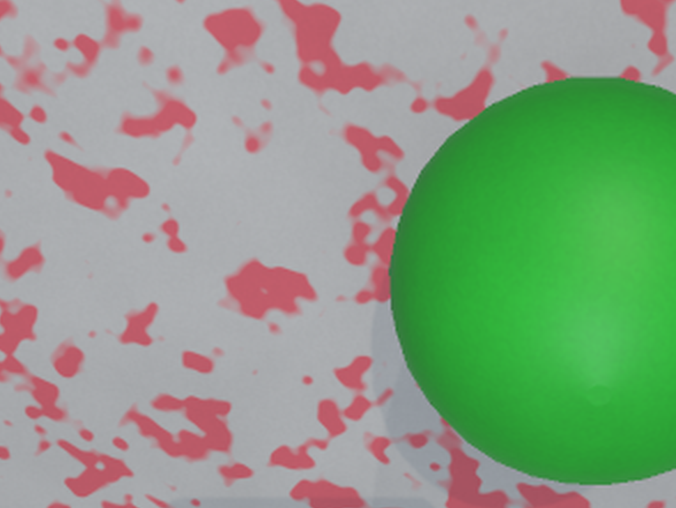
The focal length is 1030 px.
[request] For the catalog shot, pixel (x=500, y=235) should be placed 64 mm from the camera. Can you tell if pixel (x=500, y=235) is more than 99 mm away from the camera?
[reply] yep
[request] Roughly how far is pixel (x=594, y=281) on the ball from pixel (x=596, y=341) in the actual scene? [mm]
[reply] ~7 mm
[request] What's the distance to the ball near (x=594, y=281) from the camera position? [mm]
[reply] ~114 mm
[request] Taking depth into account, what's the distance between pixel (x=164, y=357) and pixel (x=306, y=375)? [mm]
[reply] ~26 mm
